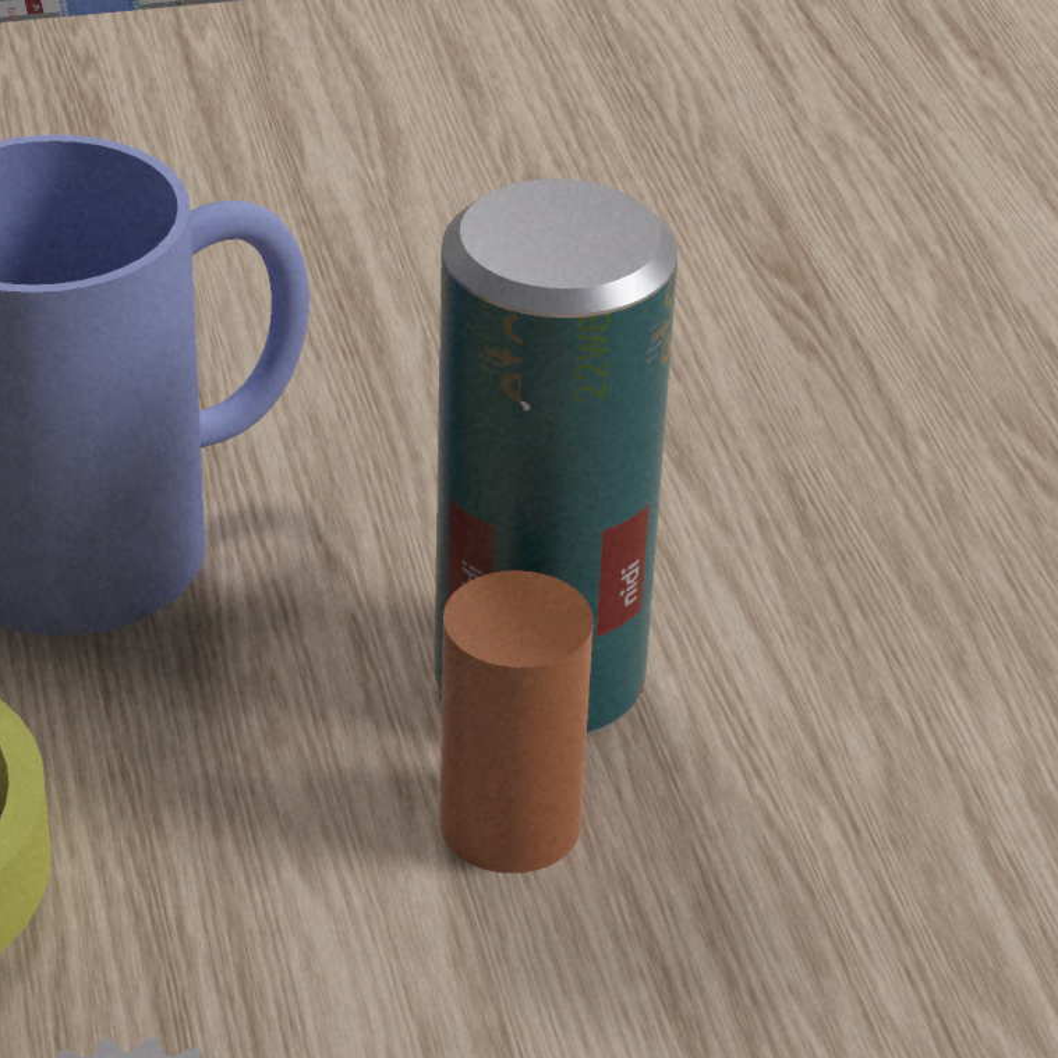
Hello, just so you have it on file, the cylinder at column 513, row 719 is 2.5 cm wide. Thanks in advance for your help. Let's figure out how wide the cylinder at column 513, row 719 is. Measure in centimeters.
2.5 cm

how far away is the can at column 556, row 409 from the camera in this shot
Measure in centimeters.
About 51.6 cm

